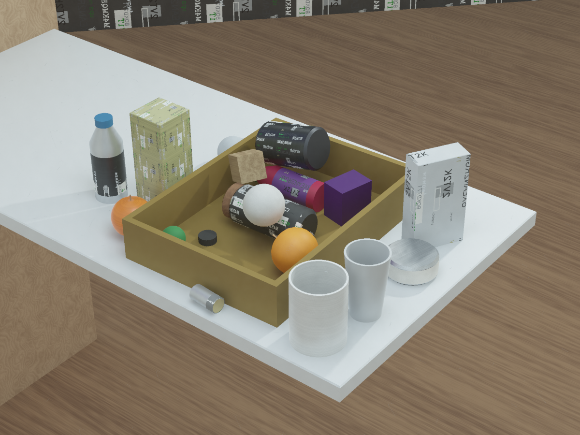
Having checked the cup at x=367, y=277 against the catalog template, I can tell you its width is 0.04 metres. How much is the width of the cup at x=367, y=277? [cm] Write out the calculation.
Real span ≈ 4.0 cm (given)
No estimate is needed, so the answer is 4.0 cm.
